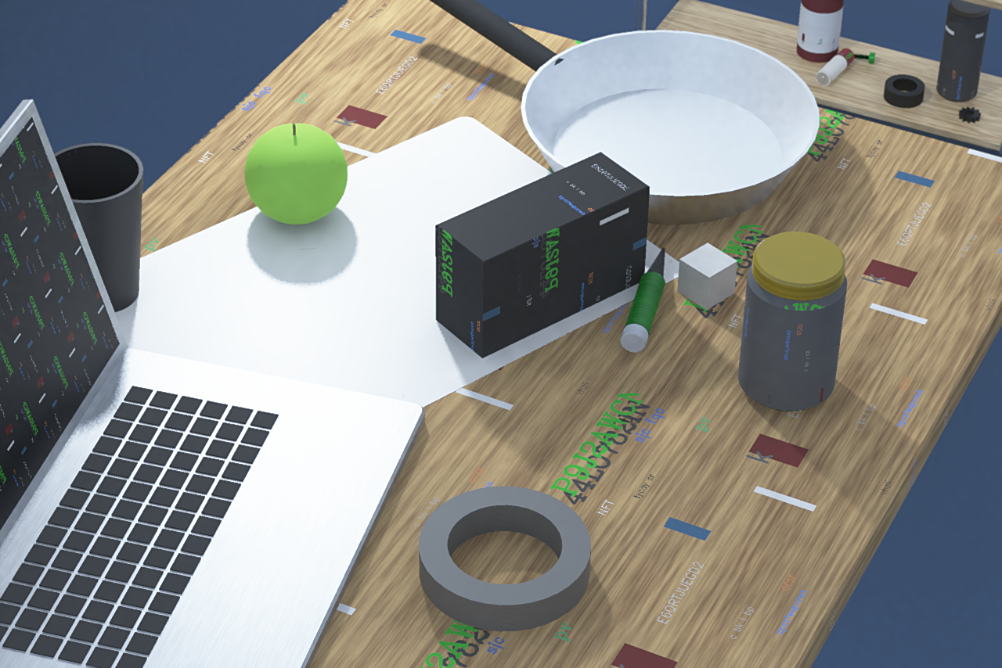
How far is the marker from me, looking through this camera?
Looks like 1.87 meters.
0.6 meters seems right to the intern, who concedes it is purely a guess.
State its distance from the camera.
Its depth is about 1.87 meters.
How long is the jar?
0.13 meters.
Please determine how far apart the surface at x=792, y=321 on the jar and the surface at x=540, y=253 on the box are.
Estimated: 0.2 meters.
